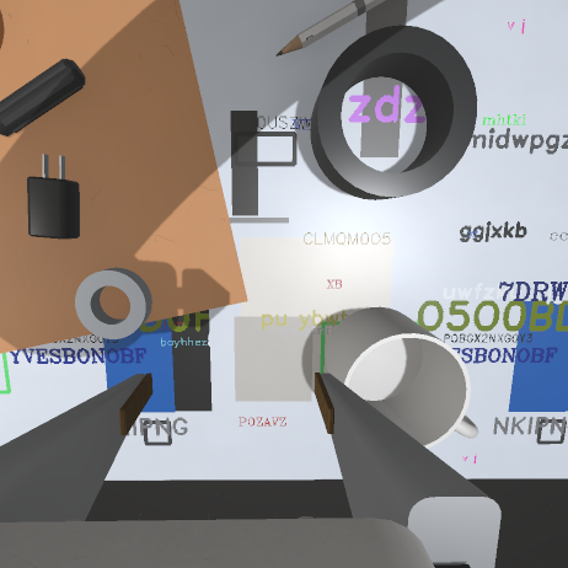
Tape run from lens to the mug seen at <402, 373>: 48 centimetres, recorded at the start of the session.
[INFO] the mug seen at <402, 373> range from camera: 48 centimetres.
